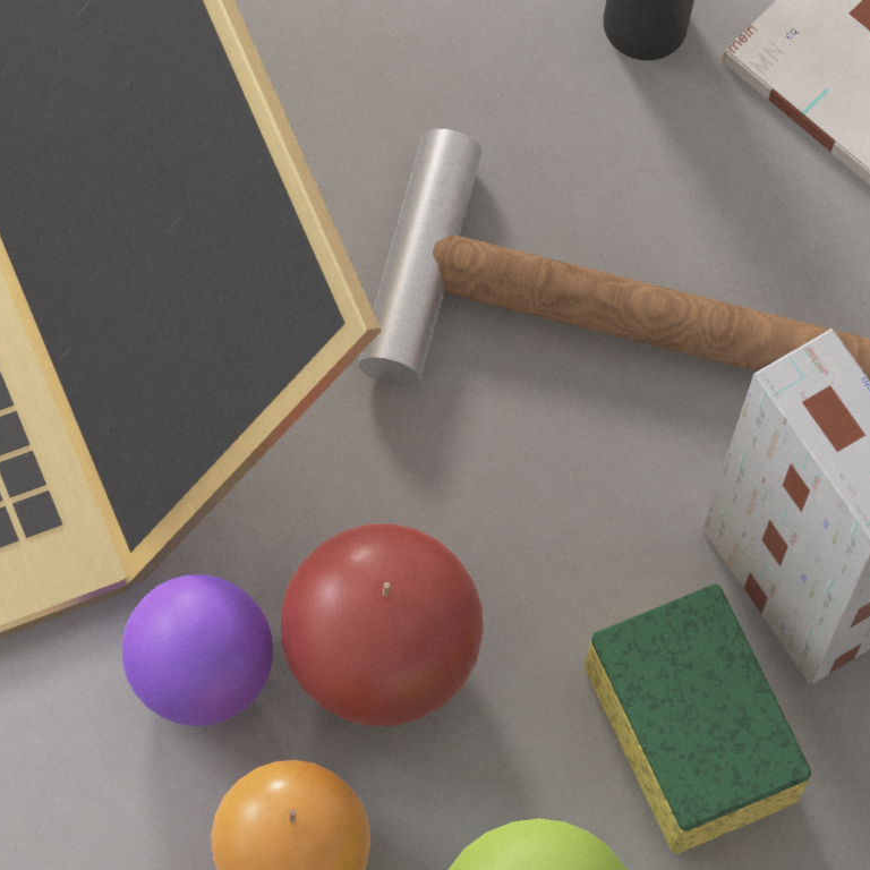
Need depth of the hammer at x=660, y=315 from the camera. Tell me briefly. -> Looks like 1.65 metres.
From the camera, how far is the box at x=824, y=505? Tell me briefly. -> The camera is 1.49 metres from the box at x=824, y=505.
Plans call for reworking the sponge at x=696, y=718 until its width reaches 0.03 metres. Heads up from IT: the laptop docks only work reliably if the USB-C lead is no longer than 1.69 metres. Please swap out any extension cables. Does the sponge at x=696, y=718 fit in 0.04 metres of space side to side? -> No
